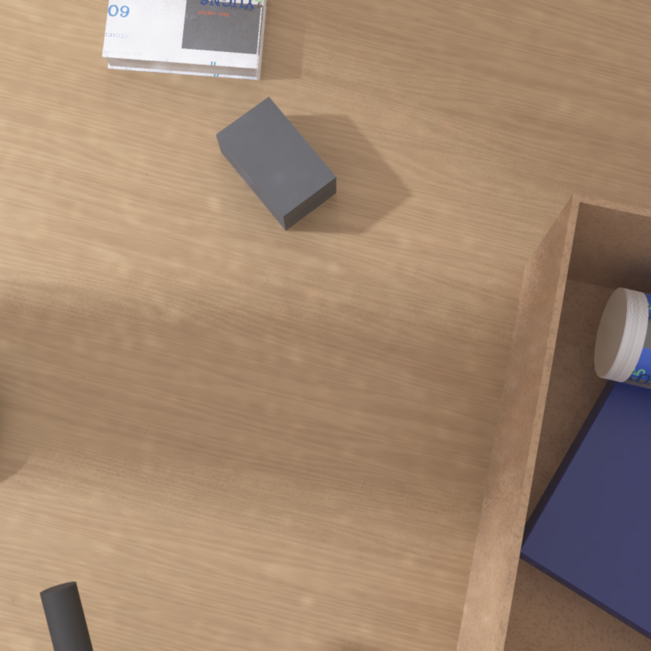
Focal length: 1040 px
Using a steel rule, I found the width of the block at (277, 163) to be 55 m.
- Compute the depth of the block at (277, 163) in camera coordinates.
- Around 780 millimetres.
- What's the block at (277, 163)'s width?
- I think there's been a mix-up: it looks like 55 millimetres, not 55 m.
